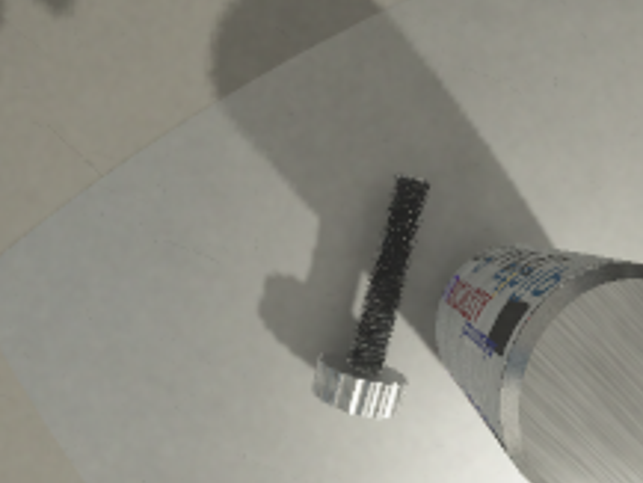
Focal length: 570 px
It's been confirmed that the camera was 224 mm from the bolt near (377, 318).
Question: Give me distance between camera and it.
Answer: 224 mm.

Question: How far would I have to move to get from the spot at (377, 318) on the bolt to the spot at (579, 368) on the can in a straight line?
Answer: 98 mm.

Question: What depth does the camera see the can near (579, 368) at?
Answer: 137 mm.

